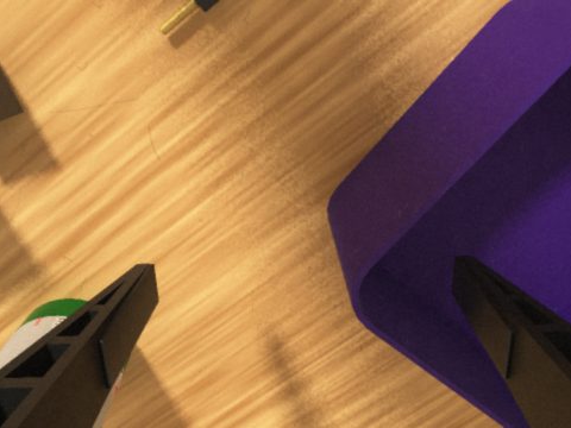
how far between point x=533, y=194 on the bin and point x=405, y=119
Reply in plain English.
Just about 7.3 cm.
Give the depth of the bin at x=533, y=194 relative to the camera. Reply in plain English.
Somewhere near 22.3 cm.
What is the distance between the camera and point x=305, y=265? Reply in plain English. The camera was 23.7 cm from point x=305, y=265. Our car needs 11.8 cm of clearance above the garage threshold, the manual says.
It's 23.7 cm away.
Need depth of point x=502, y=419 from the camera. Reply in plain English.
The camera is 18 cm from point x=502, y=419.
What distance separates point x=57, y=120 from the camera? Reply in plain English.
The camera is 20.8 cm from point x=57, y=120.
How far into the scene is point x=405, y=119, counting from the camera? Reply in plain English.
That's 20.5 cm.
